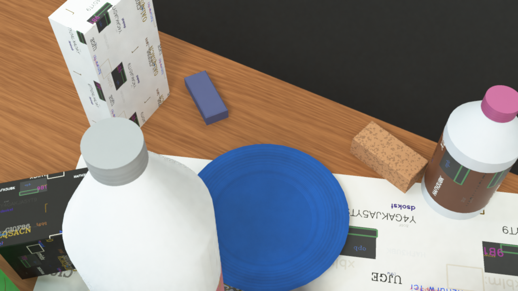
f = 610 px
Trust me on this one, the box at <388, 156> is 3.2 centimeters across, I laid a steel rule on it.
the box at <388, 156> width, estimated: 3.2 centimeters
